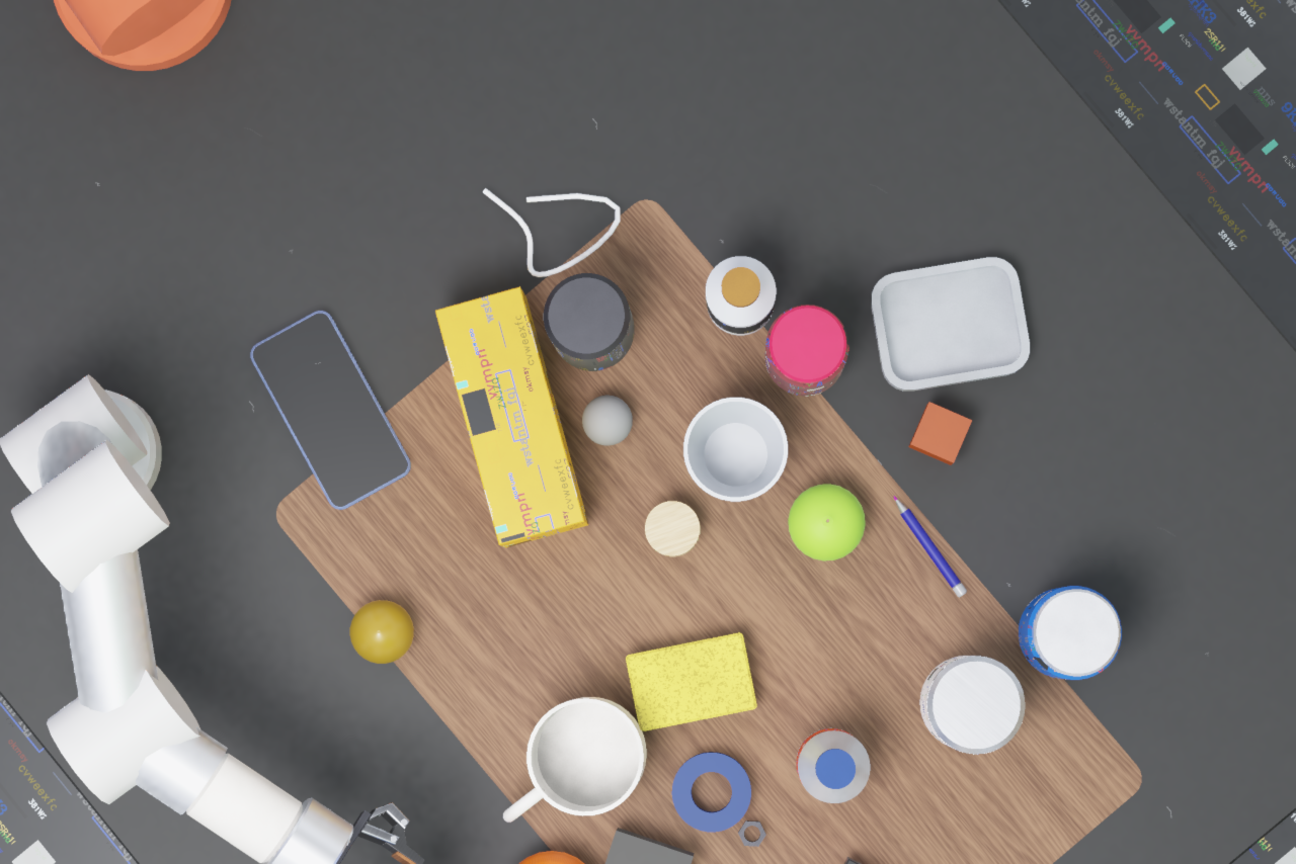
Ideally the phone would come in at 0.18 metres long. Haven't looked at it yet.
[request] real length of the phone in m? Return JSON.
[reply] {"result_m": 0.15}
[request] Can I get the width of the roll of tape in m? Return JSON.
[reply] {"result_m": 0.06}
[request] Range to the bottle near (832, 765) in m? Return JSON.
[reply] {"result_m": 2.58}
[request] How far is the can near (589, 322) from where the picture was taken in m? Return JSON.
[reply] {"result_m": 2.62}
